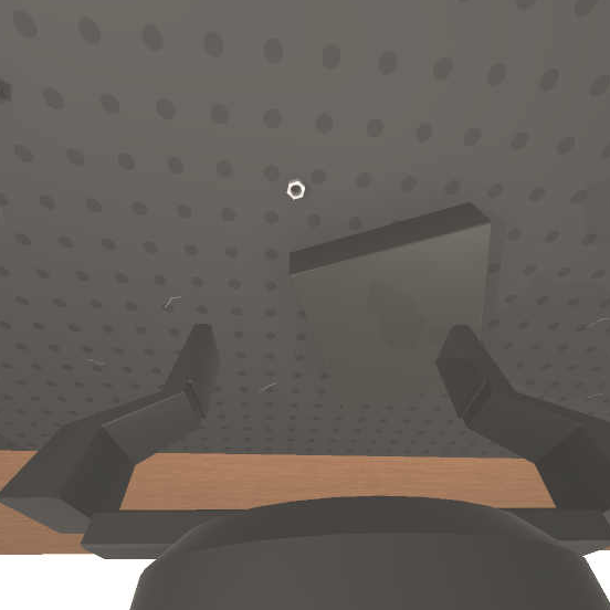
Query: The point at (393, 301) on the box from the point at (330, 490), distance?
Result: 240.3 cm
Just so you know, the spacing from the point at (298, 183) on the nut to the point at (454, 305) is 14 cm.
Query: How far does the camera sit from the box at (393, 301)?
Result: 21.5 cm
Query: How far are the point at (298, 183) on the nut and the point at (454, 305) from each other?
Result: 14 cm
